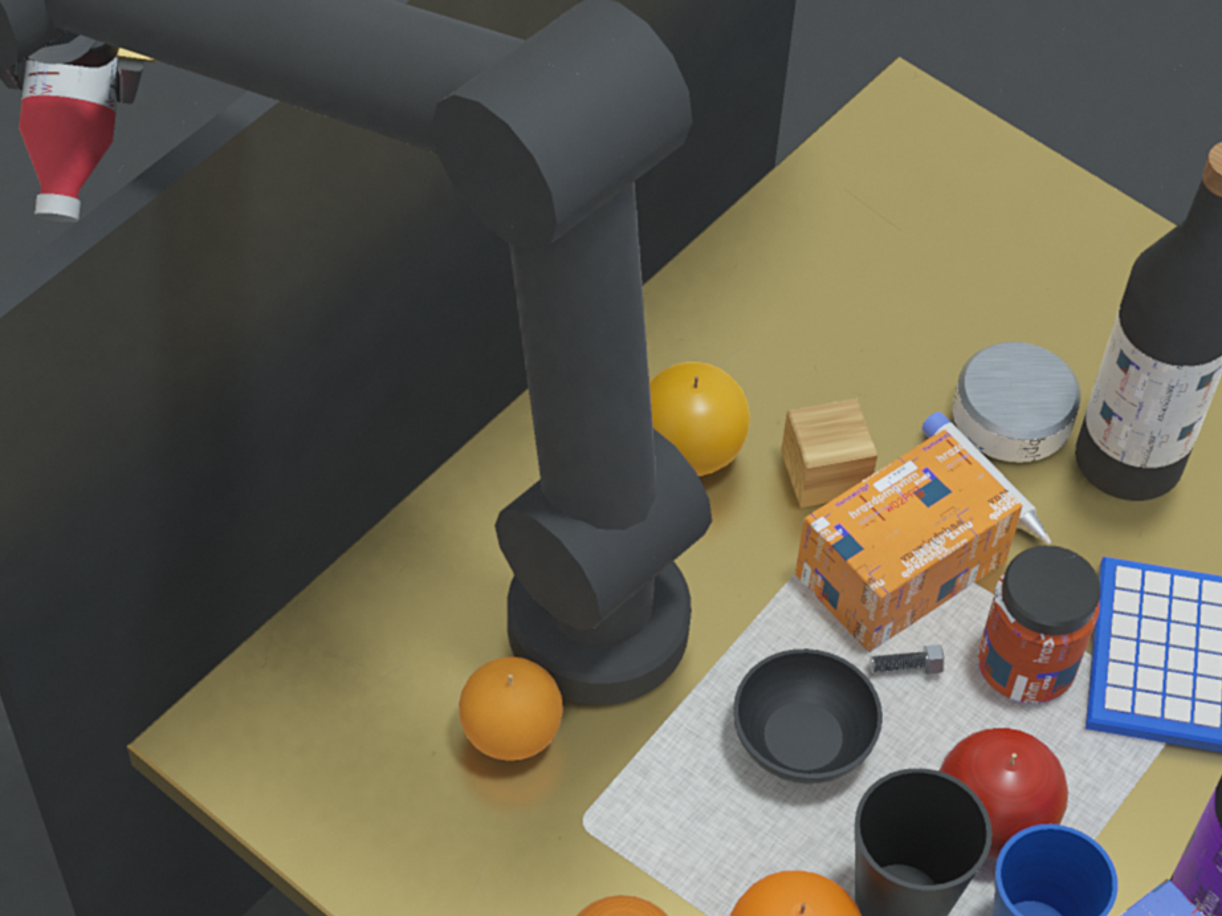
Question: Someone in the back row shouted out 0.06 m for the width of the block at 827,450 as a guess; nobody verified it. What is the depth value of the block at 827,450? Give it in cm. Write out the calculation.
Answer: Physical size ≈ 6.1 cm
Edge pixels: (785, 463), (869, 434)
Size in pixels = sqrt((869 - 785)^2 + (463 - 434)^2) = 89 px
Focal length ≈ 2510 px
Depth = focal length * physical size / size in pixels = 2510 * 6.1 / 89 = 172.0 cm
